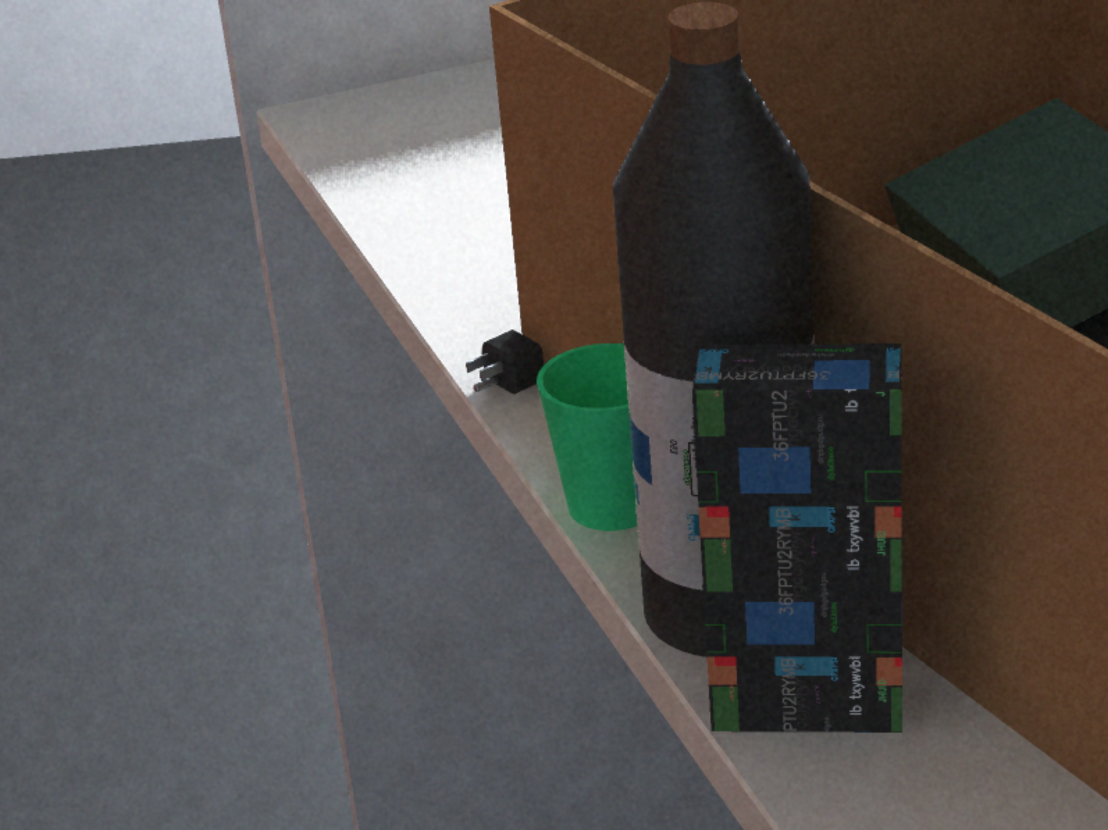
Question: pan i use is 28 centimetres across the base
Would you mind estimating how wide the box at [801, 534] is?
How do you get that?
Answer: Distance ≈ 109.3 cm
Edges: (701, 538), (901, 538)
Apparent size = 901 − 701 = 200 px
Focal length ≈ 2490 px
Actual size = distance × apparent size ÷ focal length = 109.3 × 200 ÷ 2490 = 8.8 cm
